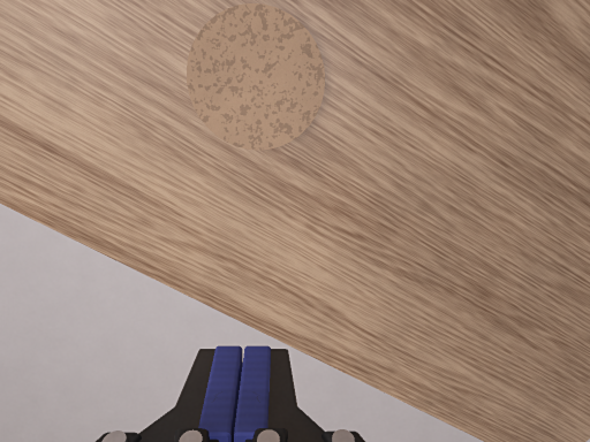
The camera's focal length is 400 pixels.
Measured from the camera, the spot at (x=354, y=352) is 36.4 cm away.
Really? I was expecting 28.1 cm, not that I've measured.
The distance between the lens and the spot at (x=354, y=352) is 36.4 cm.
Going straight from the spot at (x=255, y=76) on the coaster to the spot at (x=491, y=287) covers 25.5 cm.
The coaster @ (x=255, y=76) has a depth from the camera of 26.9 cm.
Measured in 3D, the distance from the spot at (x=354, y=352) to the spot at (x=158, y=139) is 24.8 cm.
